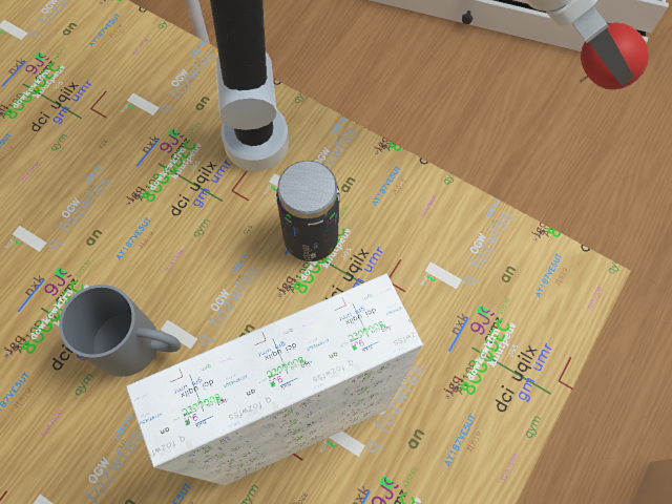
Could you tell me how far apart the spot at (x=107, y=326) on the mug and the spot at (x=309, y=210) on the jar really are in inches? About 10.8in.
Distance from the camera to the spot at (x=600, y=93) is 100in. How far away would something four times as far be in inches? 400in.
